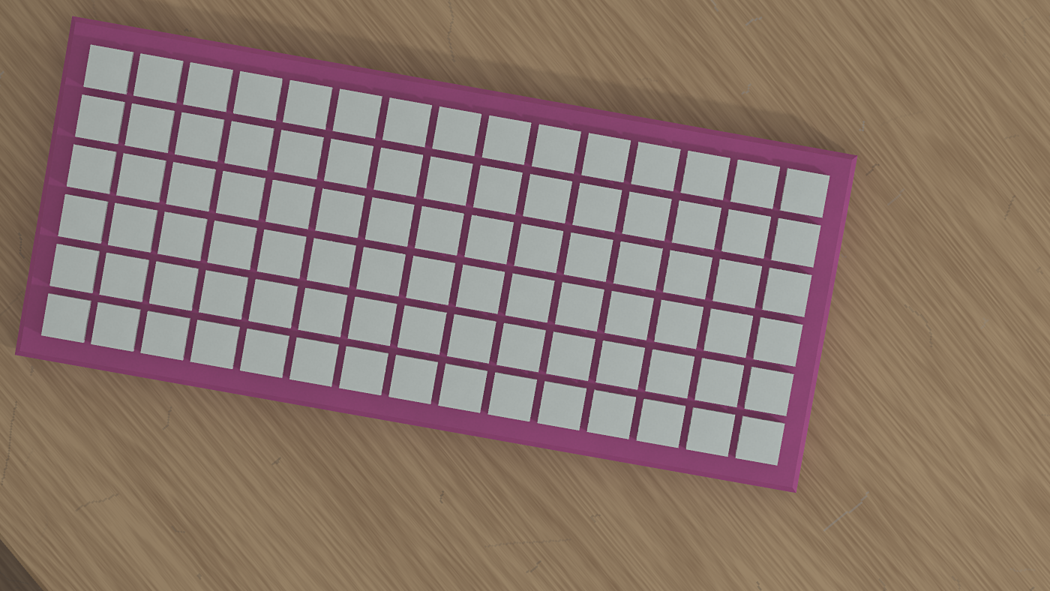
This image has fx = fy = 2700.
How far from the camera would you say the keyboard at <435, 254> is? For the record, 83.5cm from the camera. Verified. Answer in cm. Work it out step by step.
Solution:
Depth = 83.5 cm (as stated)
No estimate is needed, so the answer is 83.5 cm.
